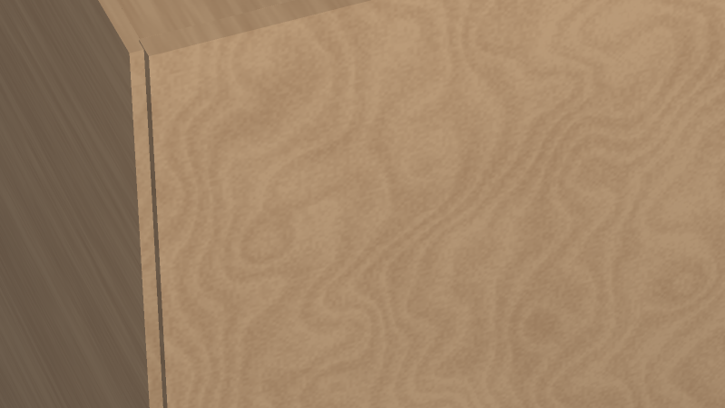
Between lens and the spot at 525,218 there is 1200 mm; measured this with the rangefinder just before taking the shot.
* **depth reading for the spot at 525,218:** 1200 mm
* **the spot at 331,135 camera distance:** 1149 mm
